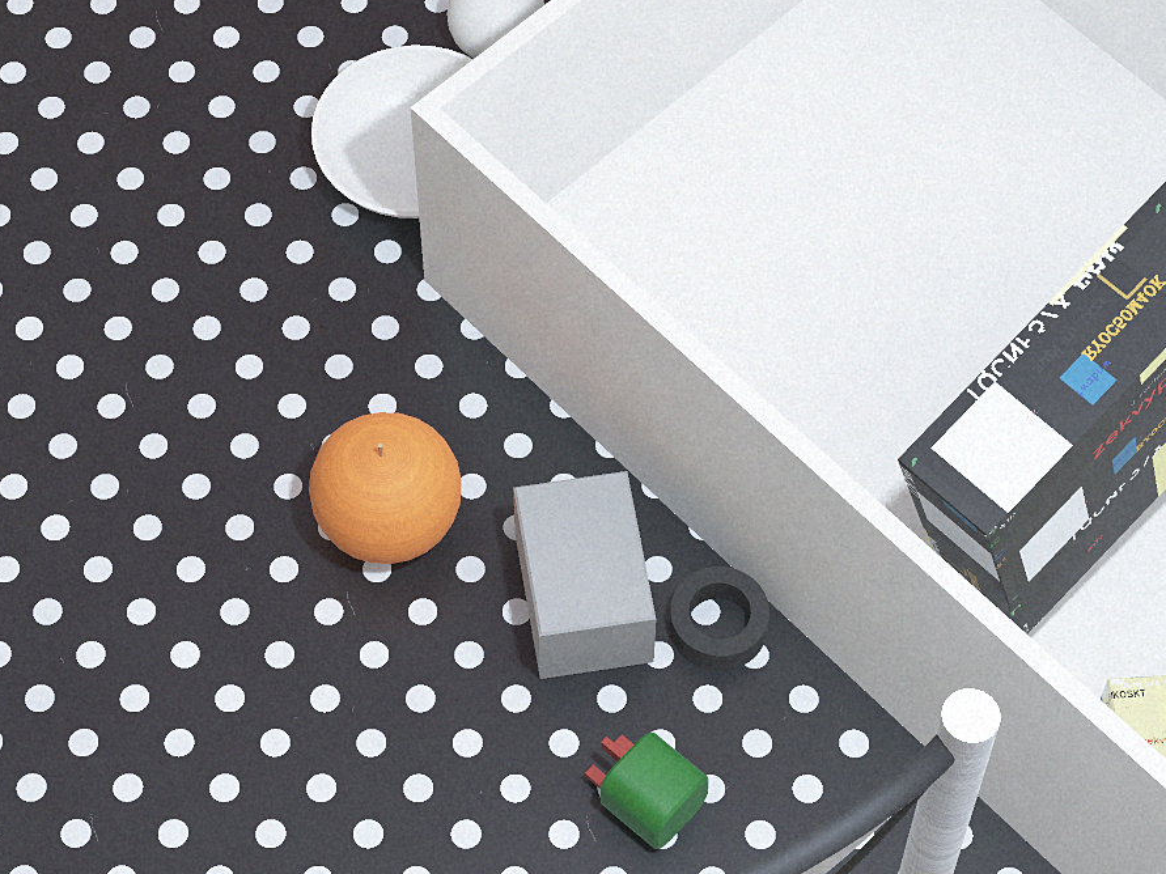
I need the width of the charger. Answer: Probably around 0.06 meters.
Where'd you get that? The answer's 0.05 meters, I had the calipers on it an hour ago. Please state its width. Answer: 0.05 meters
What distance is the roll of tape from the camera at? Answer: That's 1.38 meters.
